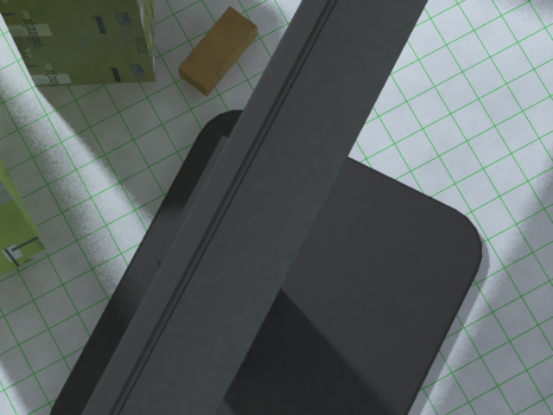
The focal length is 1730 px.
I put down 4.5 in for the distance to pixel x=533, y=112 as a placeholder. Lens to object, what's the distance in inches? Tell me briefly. It's about 37.9 in away.
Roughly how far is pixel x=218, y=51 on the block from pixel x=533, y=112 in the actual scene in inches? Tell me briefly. I'd say 7 in.
